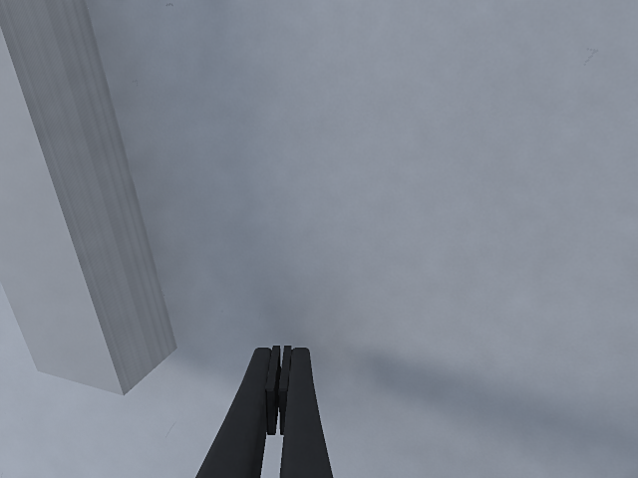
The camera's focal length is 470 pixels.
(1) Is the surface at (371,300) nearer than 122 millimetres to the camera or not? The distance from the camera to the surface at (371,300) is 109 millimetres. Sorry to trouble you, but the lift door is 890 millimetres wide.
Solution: yes
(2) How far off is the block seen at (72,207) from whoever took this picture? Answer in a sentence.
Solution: The depth is 109 millimetres.
